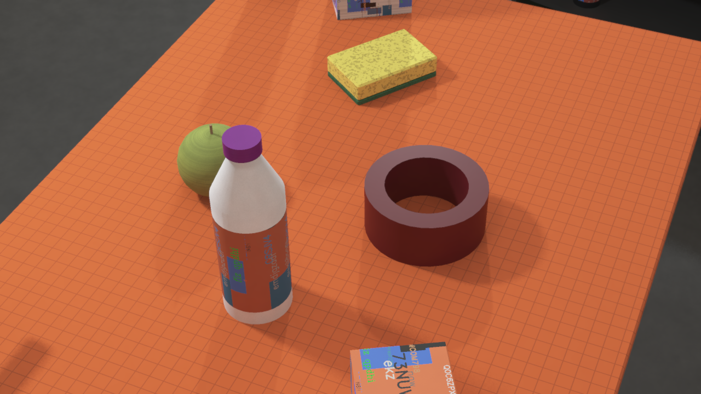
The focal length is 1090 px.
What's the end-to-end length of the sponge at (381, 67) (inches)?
4.2in
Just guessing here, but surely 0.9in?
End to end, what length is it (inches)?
4.2in
